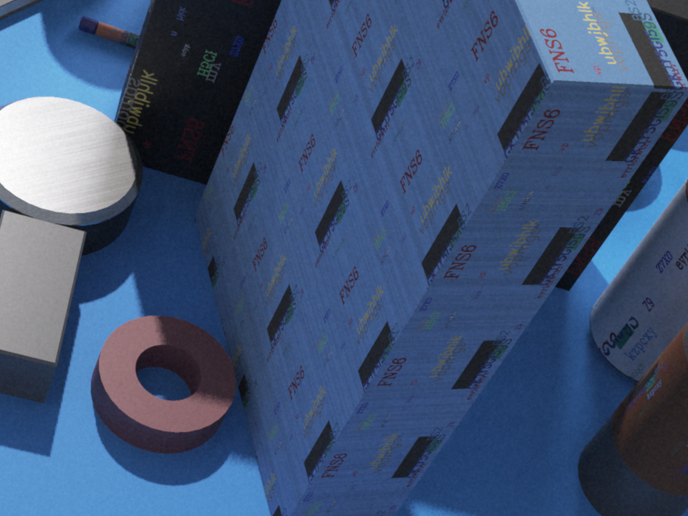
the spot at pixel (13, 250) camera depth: 0.751 m
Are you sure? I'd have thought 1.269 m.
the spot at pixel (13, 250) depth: 0.751 m
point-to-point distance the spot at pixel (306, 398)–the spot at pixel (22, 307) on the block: 0.139 m
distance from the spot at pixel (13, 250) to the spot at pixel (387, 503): 0.212 m
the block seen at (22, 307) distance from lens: 0.732 m
